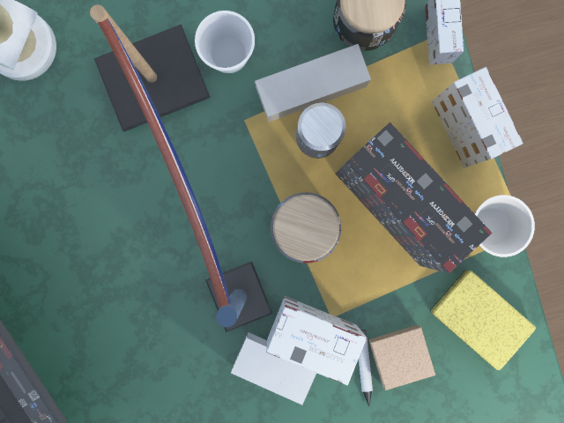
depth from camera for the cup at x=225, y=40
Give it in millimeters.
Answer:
1299
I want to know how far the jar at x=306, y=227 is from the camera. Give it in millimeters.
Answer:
1174
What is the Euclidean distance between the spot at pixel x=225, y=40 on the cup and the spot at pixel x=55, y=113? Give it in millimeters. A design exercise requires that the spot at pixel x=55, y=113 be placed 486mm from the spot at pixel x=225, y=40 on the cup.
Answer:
226
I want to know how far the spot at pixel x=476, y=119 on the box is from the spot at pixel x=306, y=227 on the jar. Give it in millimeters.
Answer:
218
